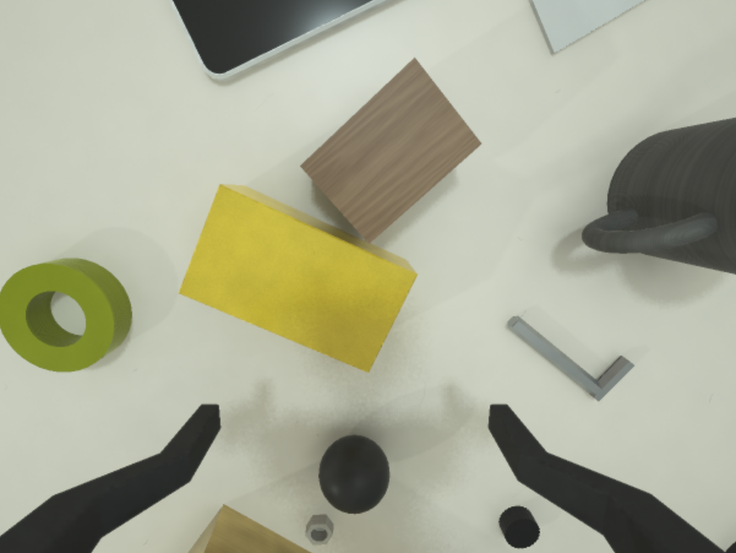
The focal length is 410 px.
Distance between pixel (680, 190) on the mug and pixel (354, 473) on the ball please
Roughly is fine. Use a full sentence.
Taking depth into account, pixel (680, 190) on the mug and pixel (354, 473) on the ball are 21 cm apart.

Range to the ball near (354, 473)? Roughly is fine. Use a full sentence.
The camera sees the ball near (354, 473) at a depth of 22 cm.

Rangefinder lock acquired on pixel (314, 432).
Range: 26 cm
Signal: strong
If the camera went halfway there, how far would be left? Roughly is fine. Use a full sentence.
That would be 13 cm.

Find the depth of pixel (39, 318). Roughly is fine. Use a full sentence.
Along the camera's viewing axis, pixel (39, 318) is 23 cm out.

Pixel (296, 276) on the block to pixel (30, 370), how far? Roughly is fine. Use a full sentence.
Taking depth into account, pixel (296, 276) on the block and pixel (30, 370) are 19 cm apart.

